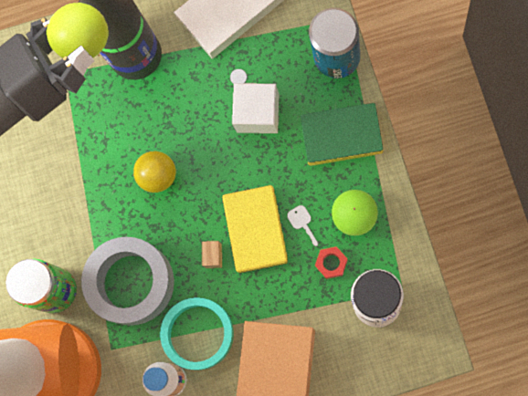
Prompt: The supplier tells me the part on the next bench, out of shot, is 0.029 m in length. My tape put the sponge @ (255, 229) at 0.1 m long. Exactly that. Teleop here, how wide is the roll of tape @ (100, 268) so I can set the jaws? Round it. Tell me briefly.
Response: 0.1 m wide.

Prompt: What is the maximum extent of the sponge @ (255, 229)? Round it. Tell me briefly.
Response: According to the information above, 0.1 m.

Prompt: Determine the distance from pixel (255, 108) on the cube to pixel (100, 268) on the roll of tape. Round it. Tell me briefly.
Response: It comes to 0.3 m.

